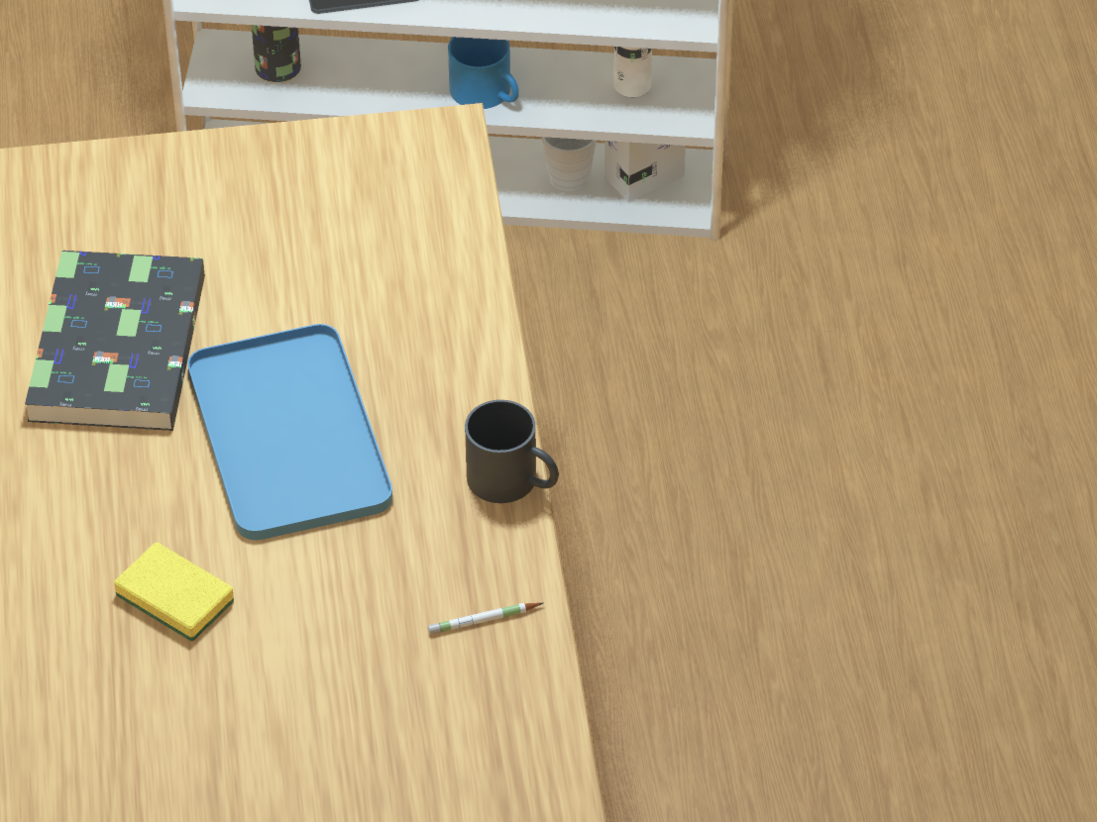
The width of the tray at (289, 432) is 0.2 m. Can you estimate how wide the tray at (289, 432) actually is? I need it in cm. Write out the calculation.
True size = 20.0 cm (from the question)
No estimate is needed, so the answer is 20.0 cm.
